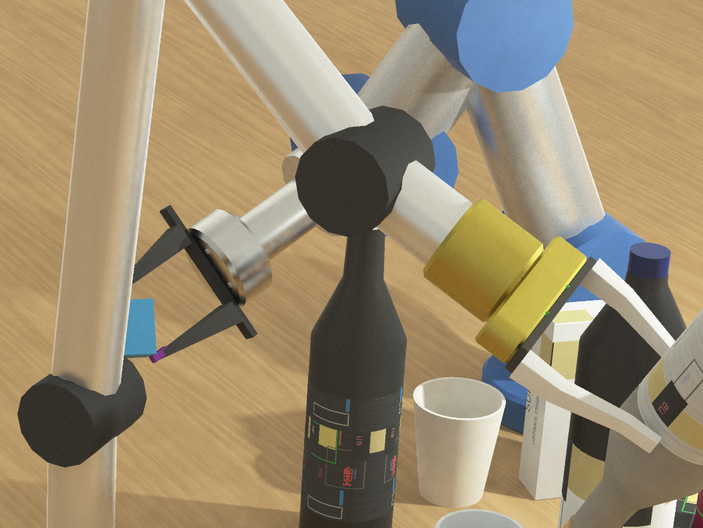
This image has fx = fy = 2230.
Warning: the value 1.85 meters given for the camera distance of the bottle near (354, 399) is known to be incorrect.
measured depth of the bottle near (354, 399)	1.73 meters
